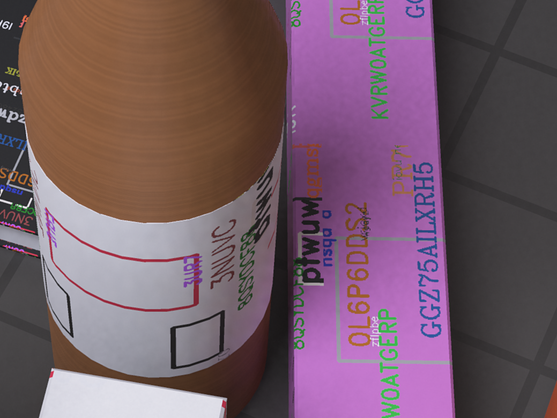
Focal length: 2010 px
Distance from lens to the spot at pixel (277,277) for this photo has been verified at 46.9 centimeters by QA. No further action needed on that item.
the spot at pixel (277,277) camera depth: 46.9 centimeters
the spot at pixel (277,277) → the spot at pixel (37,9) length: 13.3 centimeters
